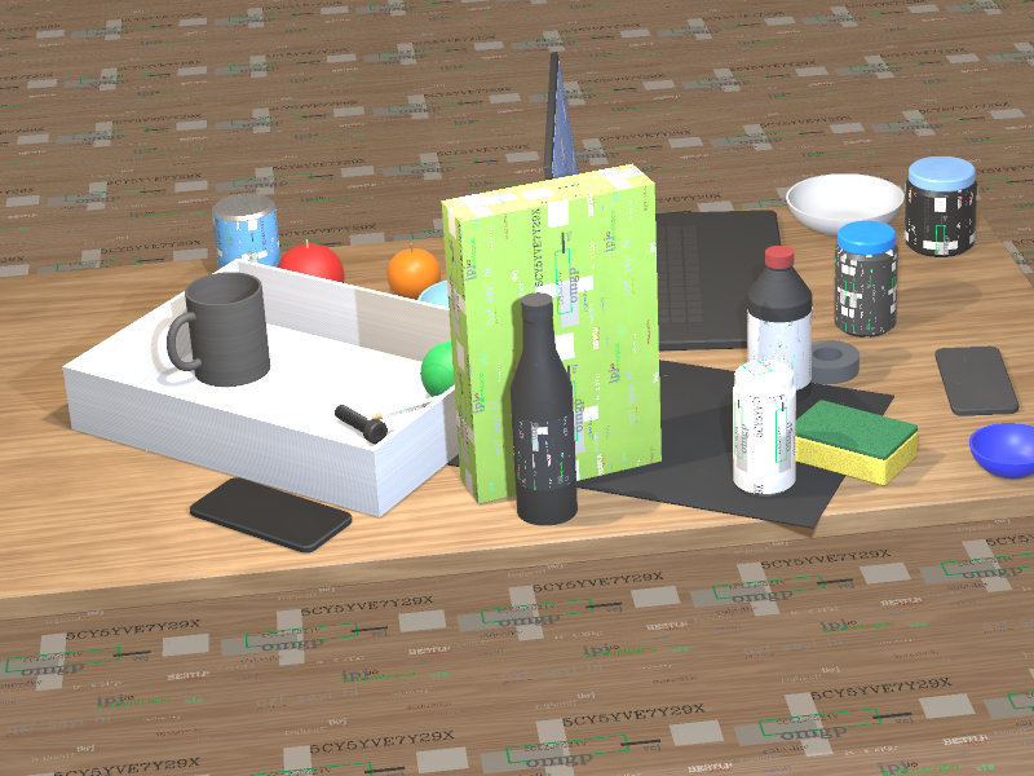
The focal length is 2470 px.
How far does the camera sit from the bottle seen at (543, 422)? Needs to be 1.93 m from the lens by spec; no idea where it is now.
2.36 m
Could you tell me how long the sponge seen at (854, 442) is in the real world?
0.12 m
